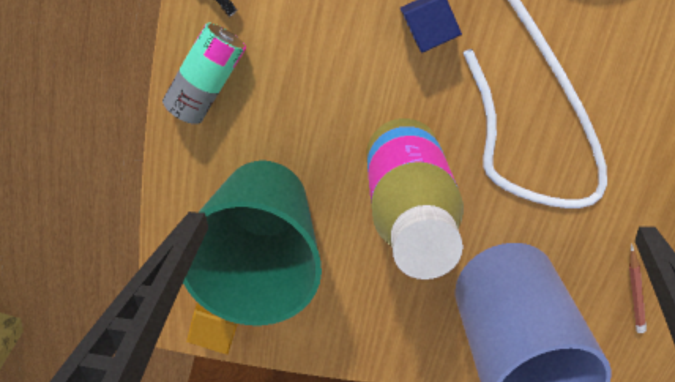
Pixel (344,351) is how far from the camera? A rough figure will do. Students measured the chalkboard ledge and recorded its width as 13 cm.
41 cm
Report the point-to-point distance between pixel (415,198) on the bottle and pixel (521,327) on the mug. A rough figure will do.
11 cm
